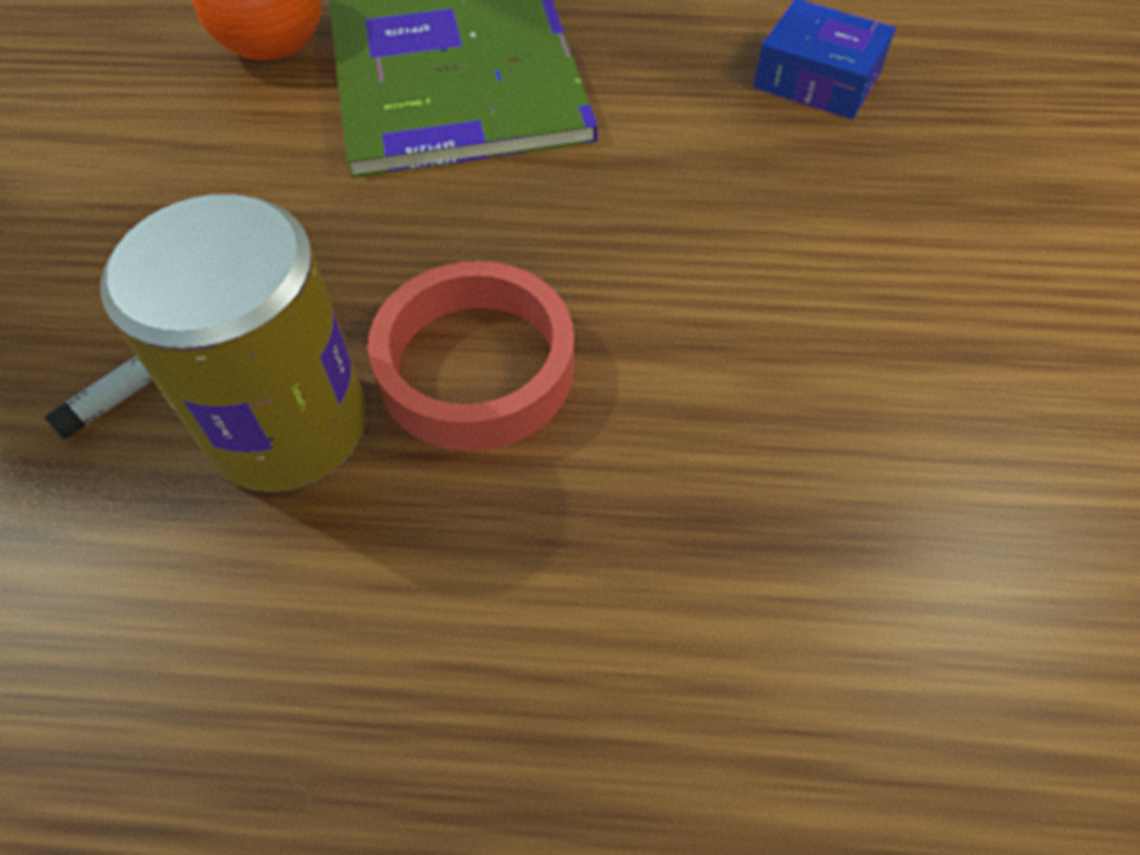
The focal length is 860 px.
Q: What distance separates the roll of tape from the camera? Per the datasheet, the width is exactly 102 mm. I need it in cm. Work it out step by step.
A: Physical size: about 10.2 cm (from the question)
Opposite edges: (369, 356), (572, 356)
Size in pixels = 572 - 369 = 203 px
Depth = focal length * physical size / size in pixels = 860 * 10.2 / 203 = 43.2 cm
